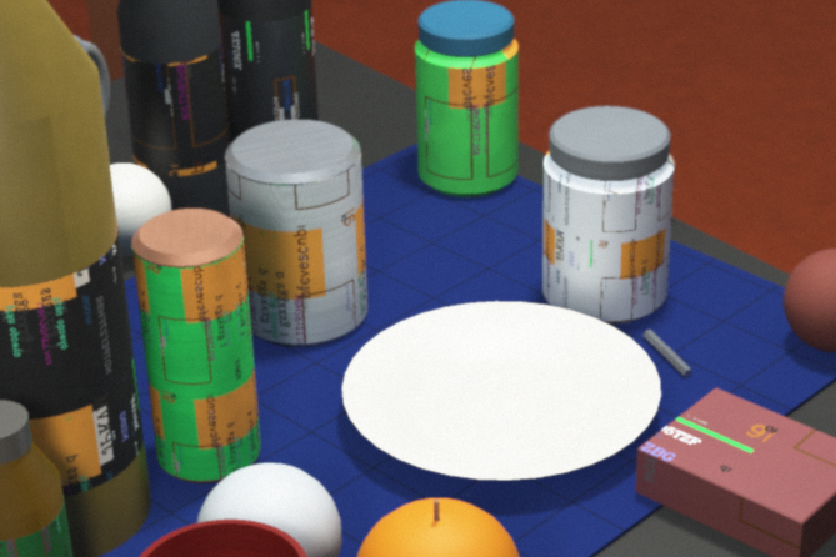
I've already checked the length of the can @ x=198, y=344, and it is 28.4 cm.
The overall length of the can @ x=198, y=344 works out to 28.4 cm.
